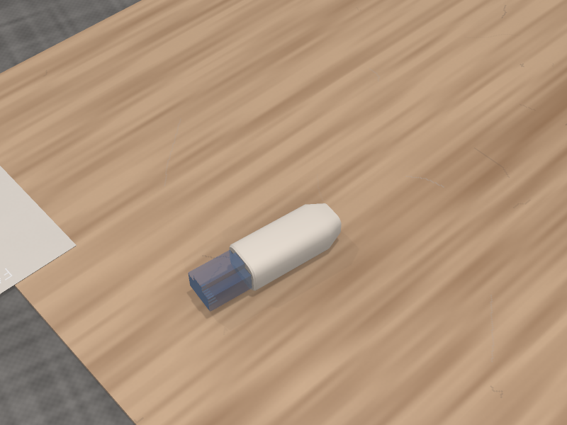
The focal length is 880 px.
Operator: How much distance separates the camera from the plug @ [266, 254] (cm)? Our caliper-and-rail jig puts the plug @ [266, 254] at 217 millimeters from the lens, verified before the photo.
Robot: 21.7 centimetres
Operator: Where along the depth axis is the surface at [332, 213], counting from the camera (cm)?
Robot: 22.7 centimetres
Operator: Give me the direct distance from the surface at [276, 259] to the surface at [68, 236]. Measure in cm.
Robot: 5.8 centimetres
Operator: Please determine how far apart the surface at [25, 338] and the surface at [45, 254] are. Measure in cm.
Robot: 2.5 centimetres
